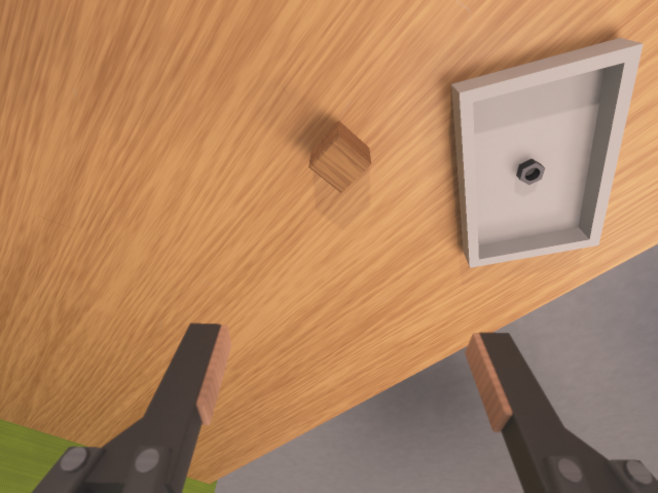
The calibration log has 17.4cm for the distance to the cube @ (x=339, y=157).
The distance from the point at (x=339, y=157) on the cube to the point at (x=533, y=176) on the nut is 10.8cm.
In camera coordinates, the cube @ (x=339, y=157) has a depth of 17.4cm.
